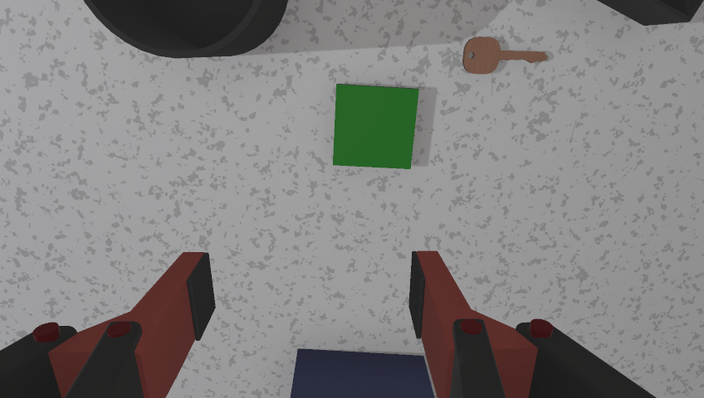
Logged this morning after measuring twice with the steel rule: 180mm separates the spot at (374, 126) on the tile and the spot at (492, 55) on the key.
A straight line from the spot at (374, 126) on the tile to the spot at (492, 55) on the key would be 180mm long.
